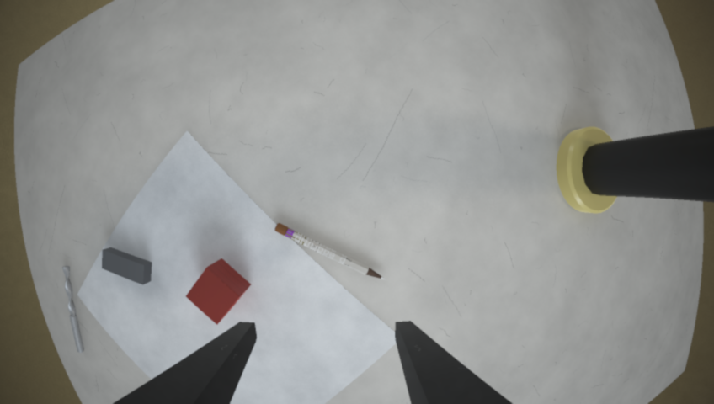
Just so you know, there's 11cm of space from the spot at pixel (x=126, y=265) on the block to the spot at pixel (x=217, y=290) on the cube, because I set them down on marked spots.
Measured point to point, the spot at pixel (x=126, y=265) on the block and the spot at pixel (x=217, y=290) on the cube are 11cm apart.
